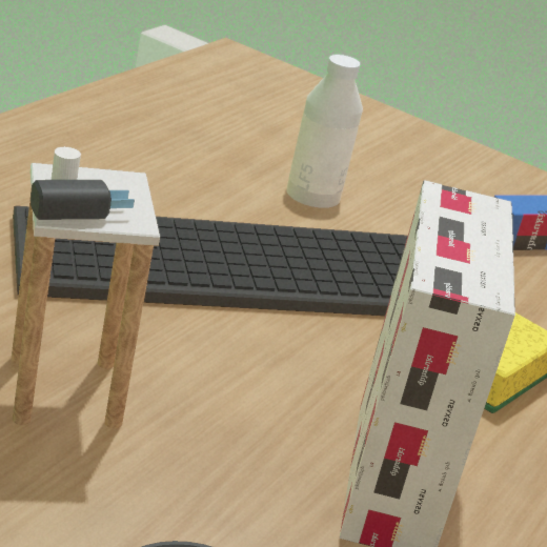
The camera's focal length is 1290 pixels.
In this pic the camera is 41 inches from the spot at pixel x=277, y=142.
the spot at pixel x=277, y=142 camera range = 41 inches
